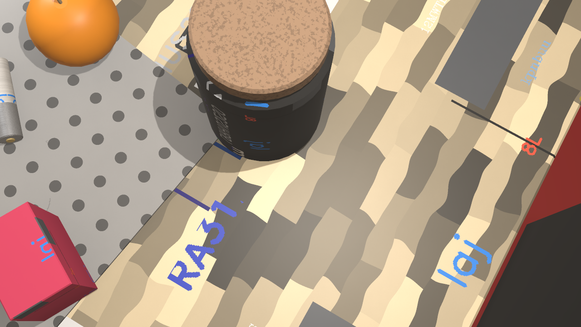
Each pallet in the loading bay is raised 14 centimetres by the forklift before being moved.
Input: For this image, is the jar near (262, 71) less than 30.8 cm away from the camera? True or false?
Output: False
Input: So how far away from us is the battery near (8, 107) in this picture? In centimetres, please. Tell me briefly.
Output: Depth: 49.2 cm.
